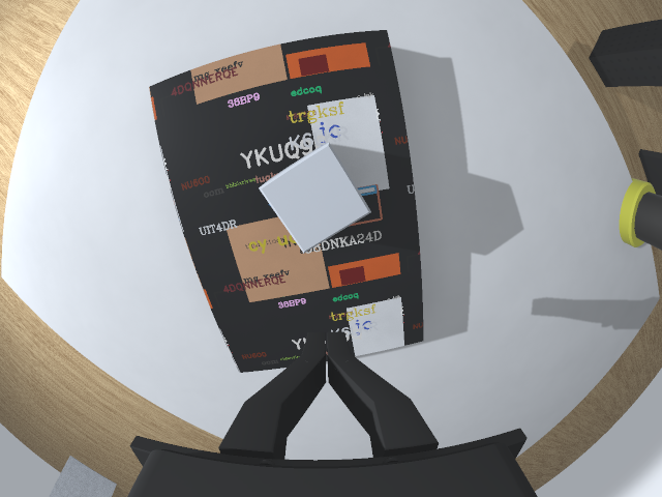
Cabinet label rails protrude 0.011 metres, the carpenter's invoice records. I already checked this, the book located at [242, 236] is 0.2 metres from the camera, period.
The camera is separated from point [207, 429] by 0.313 metres.
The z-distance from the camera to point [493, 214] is 0.233 metres.
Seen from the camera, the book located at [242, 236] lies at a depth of 0.2 metres.
